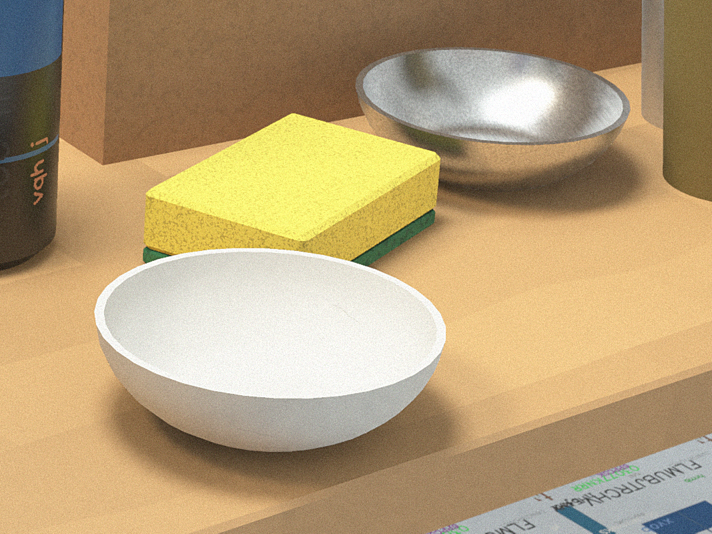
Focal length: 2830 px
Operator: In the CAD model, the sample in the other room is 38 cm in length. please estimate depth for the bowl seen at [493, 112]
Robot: roughly 118 cm
